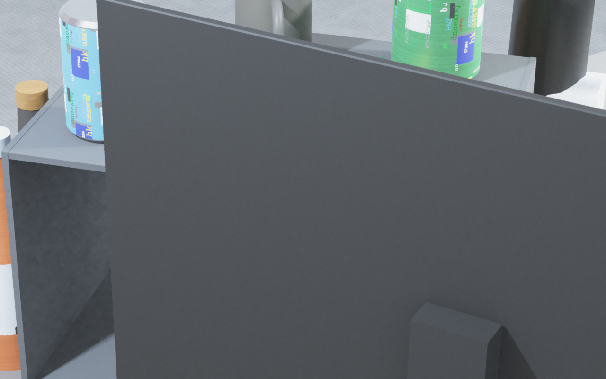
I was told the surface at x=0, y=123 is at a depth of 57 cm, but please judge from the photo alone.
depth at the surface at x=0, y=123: 363 cm
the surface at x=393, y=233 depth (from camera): 106 cm
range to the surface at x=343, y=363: 113 cm
